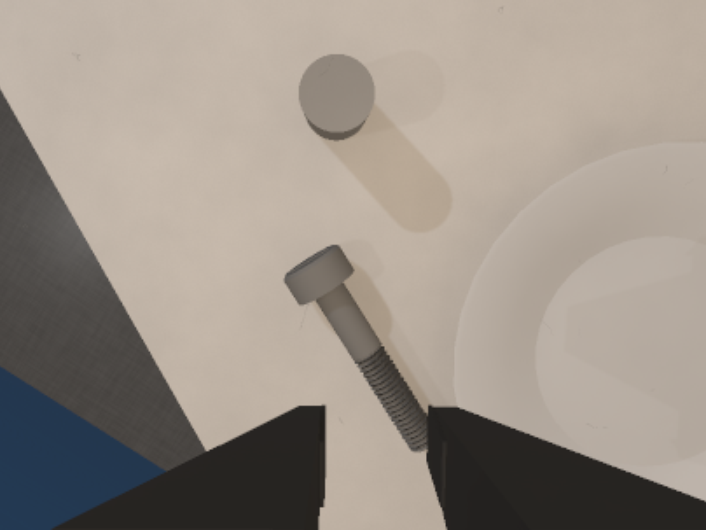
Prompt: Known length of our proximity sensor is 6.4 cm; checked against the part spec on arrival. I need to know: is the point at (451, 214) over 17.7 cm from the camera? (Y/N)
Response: Y

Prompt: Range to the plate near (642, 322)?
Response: 27.4 cm

